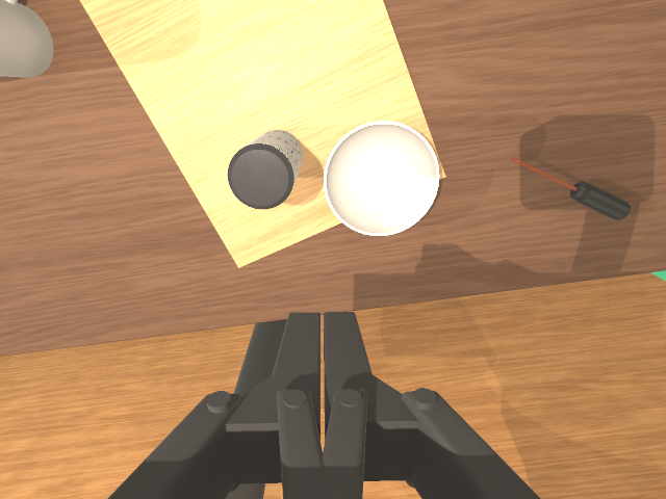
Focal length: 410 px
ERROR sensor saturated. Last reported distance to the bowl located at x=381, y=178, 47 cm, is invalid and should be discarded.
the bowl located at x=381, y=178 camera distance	45 cm.
